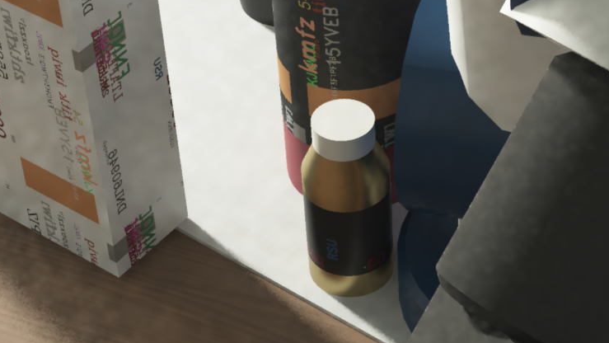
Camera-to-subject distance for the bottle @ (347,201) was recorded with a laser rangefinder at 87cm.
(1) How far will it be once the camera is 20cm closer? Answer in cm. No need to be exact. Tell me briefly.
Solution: It works out to 67cm.
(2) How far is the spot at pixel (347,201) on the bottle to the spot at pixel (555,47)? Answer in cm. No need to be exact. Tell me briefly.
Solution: I get 18cm.
